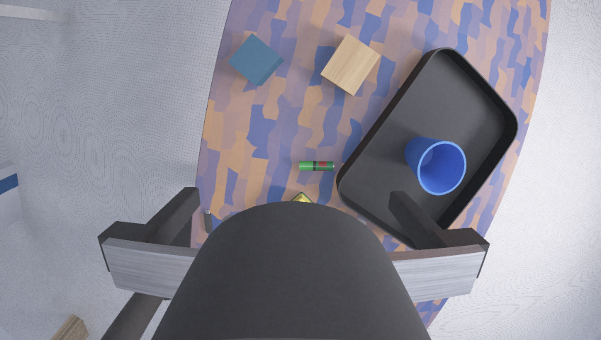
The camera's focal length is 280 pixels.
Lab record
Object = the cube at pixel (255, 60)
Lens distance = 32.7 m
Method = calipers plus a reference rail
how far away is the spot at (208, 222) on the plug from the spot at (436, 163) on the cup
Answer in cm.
37.9 centimetres
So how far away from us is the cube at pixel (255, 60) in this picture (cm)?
It looks closer to 32.7 centimetres, so I'd double-check that 32.7 m.
